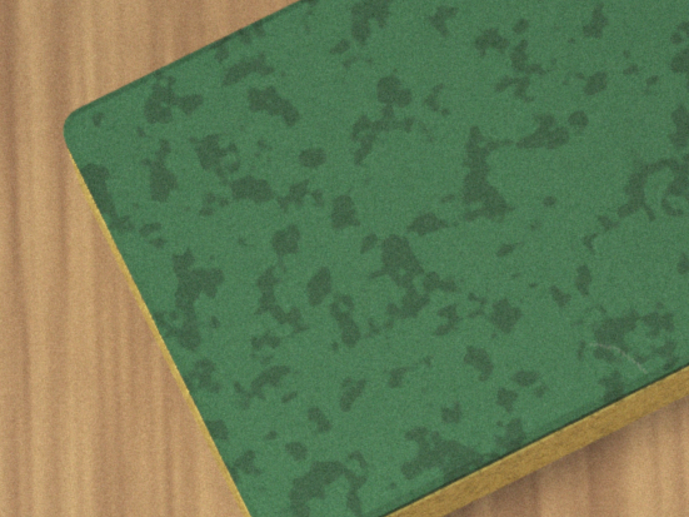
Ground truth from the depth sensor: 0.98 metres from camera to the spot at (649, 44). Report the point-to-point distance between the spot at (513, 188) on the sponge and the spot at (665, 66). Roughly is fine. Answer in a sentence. I get 0.03 metres.
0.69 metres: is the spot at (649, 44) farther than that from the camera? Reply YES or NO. YES
